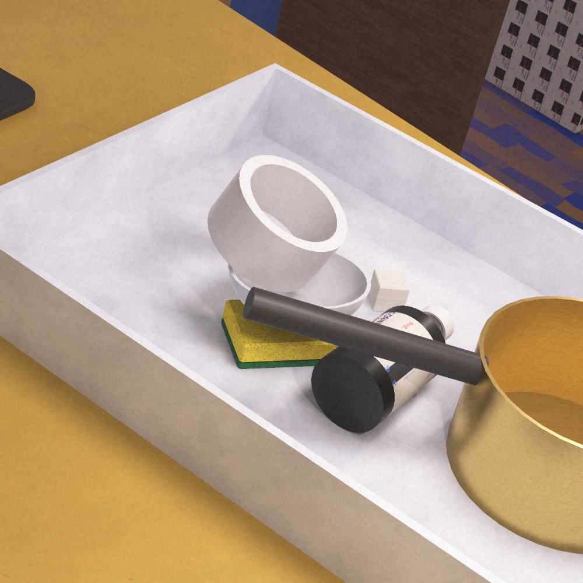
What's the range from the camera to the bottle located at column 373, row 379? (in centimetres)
94 cm
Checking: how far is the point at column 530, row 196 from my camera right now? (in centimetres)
319 cm
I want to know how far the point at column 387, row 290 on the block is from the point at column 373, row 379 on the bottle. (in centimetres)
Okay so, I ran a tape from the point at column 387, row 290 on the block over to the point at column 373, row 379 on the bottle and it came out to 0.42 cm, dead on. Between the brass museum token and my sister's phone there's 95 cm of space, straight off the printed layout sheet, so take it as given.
It looks closer to 16 cm, so I'd double-check that 0.42 cm.
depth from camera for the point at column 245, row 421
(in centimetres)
86 cm
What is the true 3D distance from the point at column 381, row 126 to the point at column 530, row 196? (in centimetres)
205 cm
